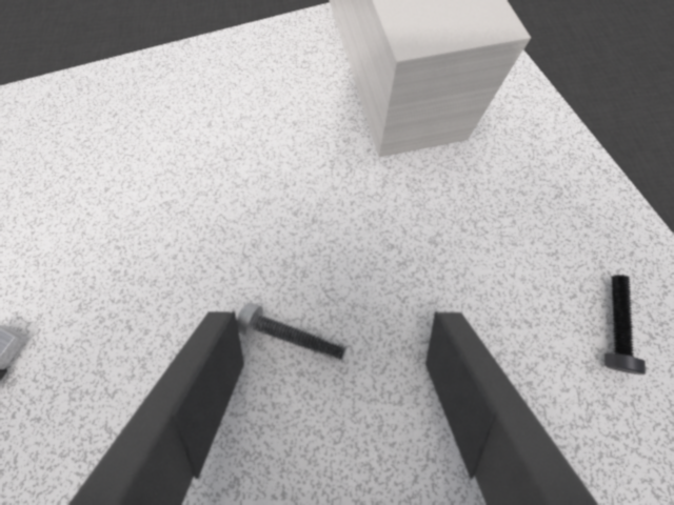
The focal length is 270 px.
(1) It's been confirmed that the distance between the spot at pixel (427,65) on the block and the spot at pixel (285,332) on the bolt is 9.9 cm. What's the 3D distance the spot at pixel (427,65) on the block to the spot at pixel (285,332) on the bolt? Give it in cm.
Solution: 9.9 cm
